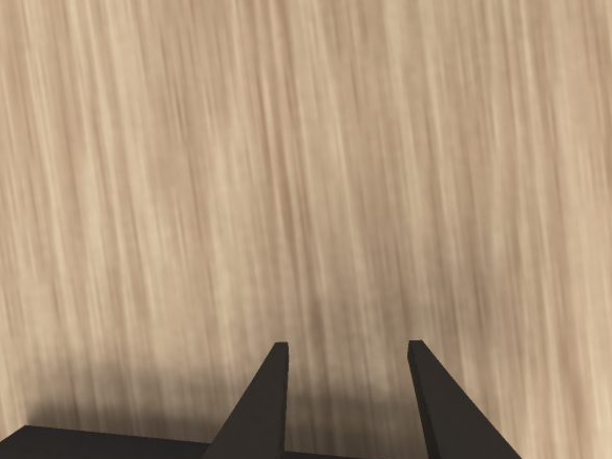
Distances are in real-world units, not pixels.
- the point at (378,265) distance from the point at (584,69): 10.7 centimetres
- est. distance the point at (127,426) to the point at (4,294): 7.4 centimetres
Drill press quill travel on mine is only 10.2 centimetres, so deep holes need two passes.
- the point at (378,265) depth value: 18.8 centimetres
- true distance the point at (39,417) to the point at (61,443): 2.1 centimetres
